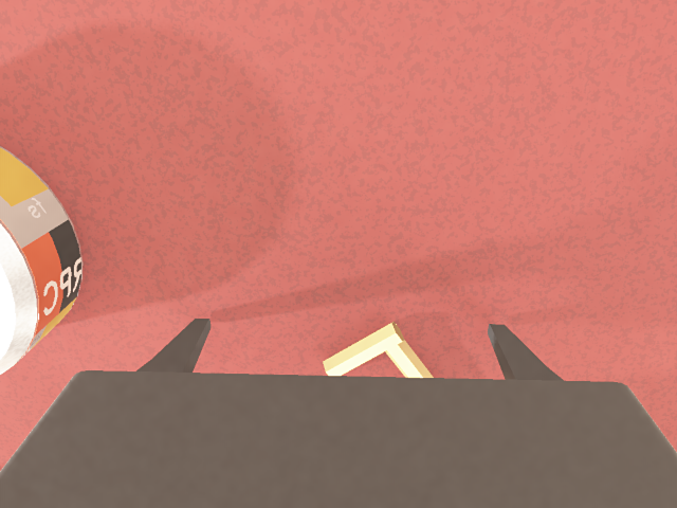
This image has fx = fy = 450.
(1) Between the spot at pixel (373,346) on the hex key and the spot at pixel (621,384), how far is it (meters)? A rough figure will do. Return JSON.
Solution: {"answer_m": 0.08}
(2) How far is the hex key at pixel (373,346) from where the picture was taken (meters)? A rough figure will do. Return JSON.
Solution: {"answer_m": 0.17}
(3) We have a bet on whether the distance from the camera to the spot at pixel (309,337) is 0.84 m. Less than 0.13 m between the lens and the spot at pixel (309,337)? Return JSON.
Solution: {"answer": false}
